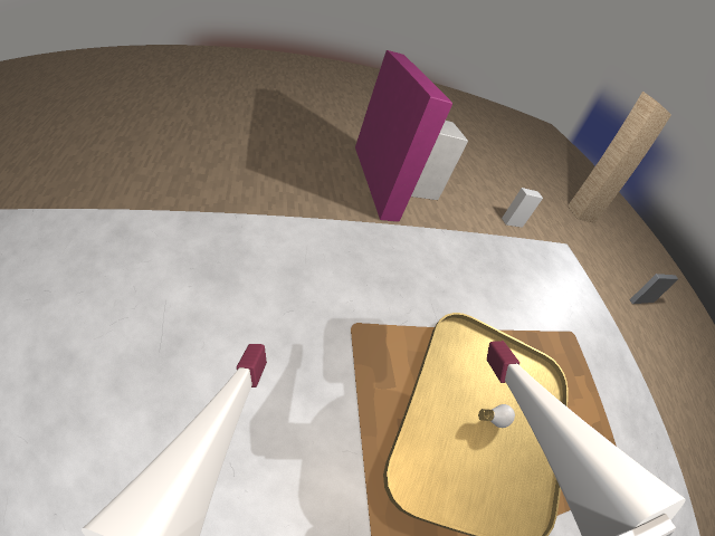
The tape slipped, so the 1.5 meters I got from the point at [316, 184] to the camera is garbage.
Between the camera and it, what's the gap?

2.036 meters

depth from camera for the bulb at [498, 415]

0.359 meters

